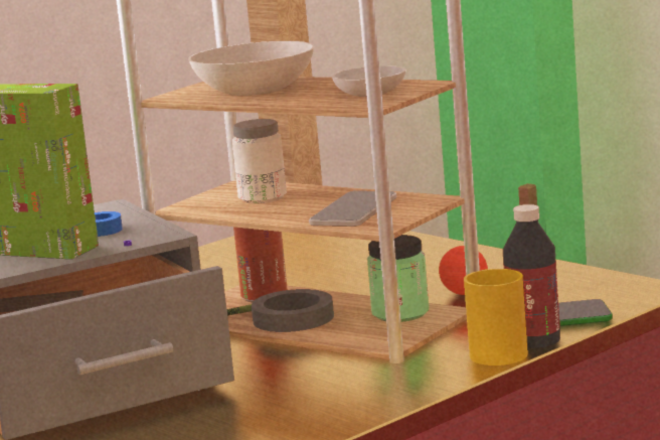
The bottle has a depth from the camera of 200cm.
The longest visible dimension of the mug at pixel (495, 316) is 12cm.
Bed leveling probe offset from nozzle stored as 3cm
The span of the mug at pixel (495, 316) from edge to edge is 7cm.
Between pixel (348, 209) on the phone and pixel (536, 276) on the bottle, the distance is 25cm.
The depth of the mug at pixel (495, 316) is 196cm.
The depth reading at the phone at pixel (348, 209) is 210cm.
